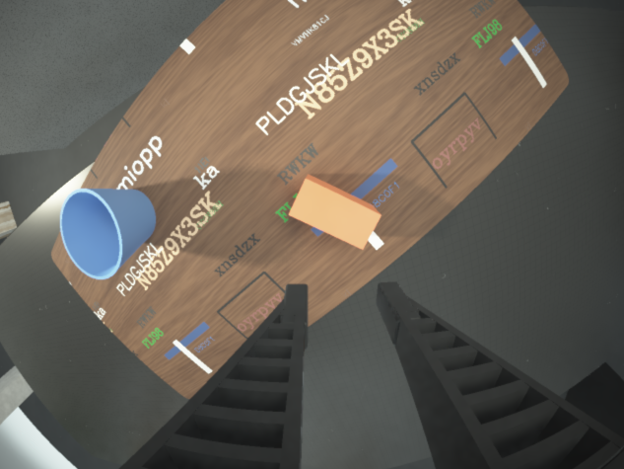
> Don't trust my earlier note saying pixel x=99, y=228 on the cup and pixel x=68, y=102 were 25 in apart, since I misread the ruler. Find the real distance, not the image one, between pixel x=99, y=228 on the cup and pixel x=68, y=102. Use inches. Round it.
roughly 28 in
